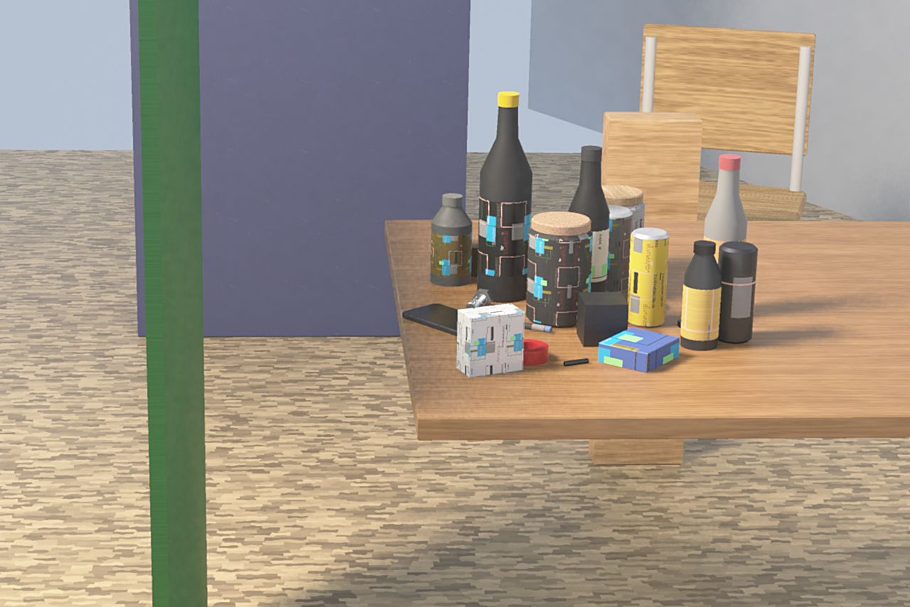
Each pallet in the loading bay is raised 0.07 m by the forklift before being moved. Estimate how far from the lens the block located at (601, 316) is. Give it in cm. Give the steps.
True size ≈ 6.8 cm
Edge pixels: (577, 319), (628, 319)
Size in the image = 628 − 577 = 51 px
Focal length ≈ 1990 px
Distance = focal length × true size / size in the image = 1990 × 6.8 / 51 = 265.3 cm
